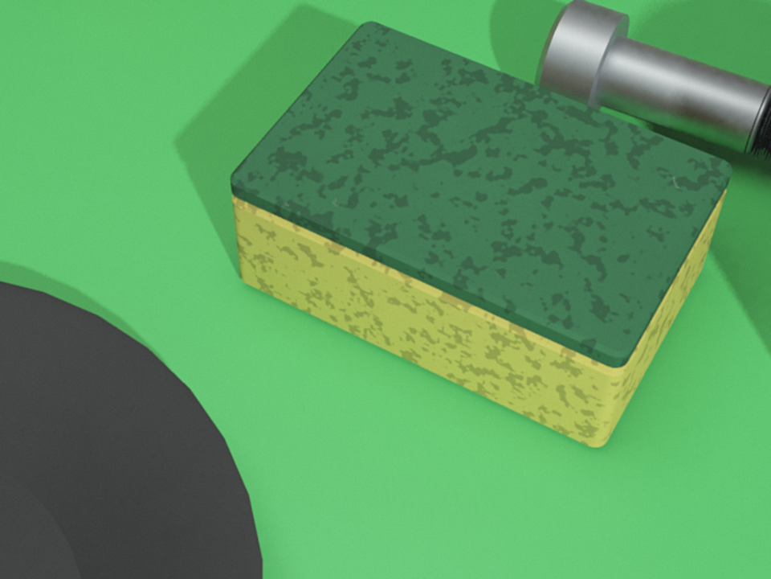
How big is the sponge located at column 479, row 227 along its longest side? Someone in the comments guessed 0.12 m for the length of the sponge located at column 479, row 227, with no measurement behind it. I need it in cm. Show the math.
Distance ≈ 33.8 cm
Opposite edges: (275, 122), (677, 313)
Apparent size = √((677 − 275)² + (313 − 122)²) = 445 px
Focal length ≈ 1400 px
Physical size = distance × apparent size / focal length = 33.8 × 445 / 1400 = 10.7 cm
